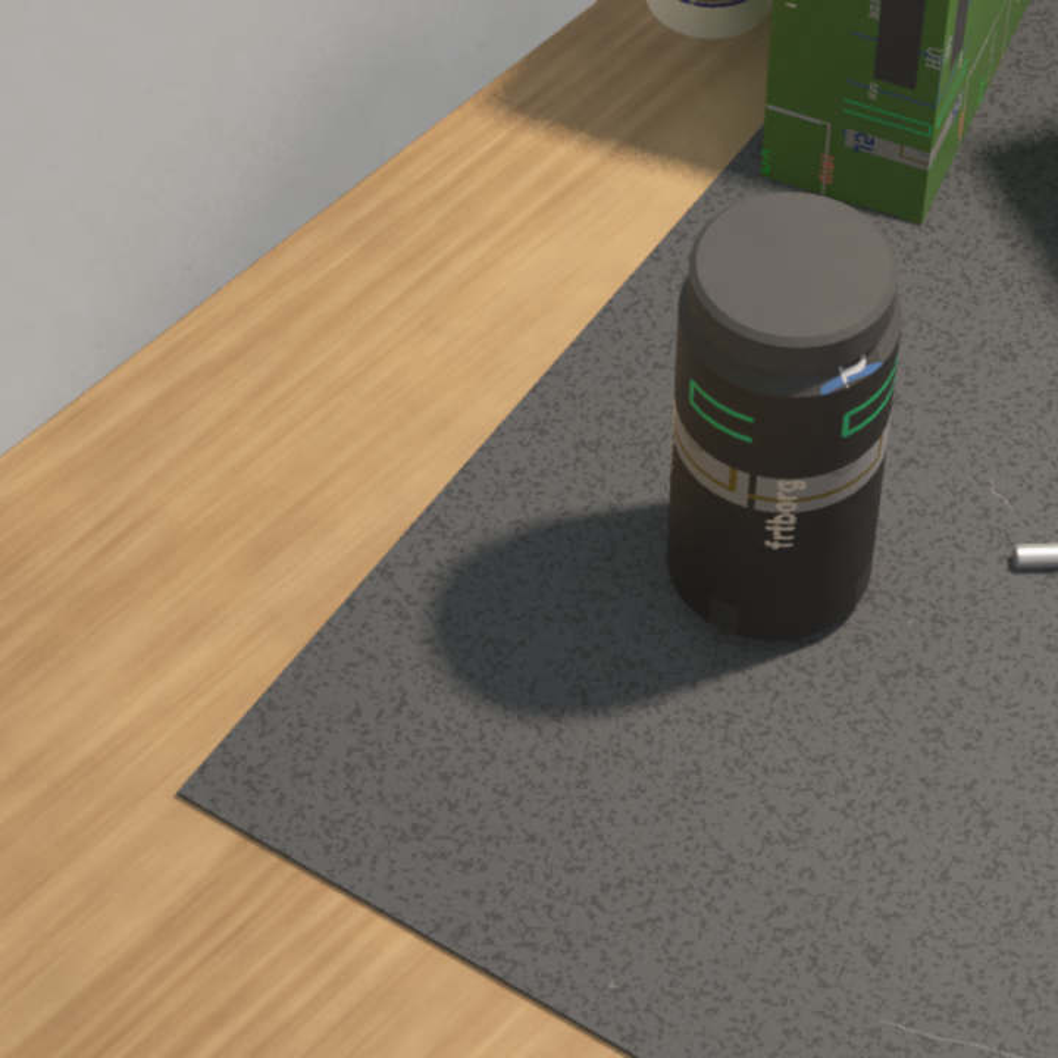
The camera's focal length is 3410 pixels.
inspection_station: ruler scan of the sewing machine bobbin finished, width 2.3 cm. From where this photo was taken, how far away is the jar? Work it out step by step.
True span ≈ 6.2 cm
Edge pixels: (674, 410), (889, 422)
Apparent span = √((889 − 674)² + (422 − 410)²) = 215 px
Distance = focal length × true span / apparent span = 3410 × 6.2 / 215 = 98.3 cm
